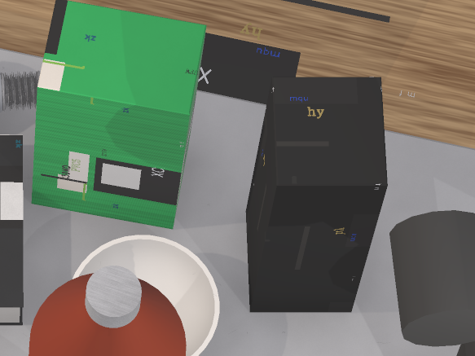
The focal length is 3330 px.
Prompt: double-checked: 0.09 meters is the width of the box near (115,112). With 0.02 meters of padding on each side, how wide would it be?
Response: 0.13 meters.

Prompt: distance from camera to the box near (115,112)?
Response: 1.92 meters.

